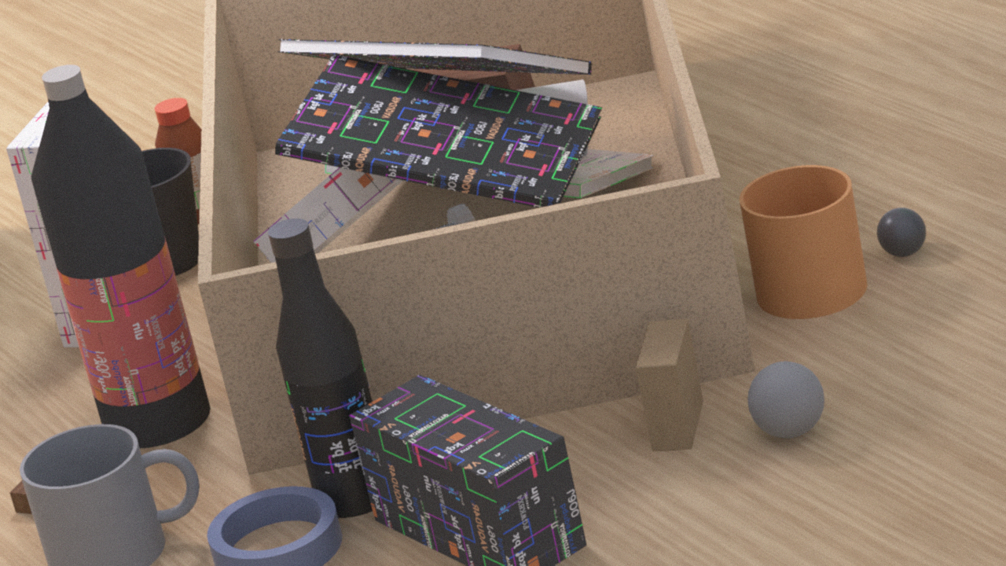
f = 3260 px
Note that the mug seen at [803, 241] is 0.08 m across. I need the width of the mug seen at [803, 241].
0.08 m
